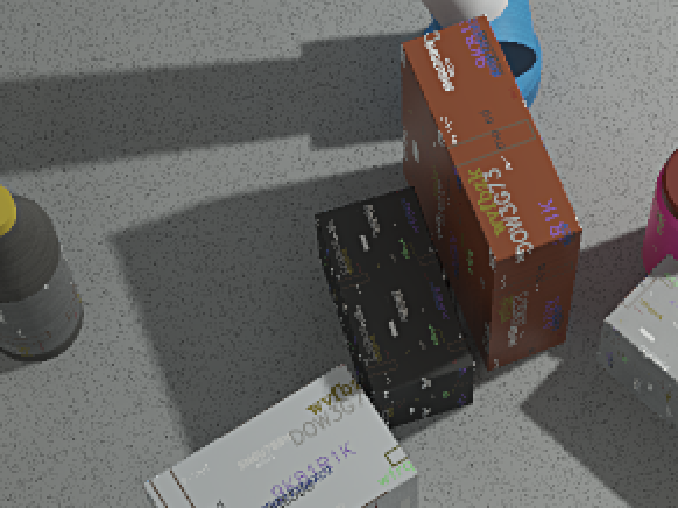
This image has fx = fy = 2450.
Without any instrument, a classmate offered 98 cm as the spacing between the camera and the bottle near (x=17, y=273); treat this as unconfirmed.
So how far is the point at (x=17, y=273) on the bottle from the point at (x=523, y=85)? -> ~37 cm
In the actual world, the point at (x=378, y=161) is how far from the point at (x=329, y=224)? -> ~11 cm
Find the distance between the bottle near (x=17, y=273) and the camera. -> ~147 cm
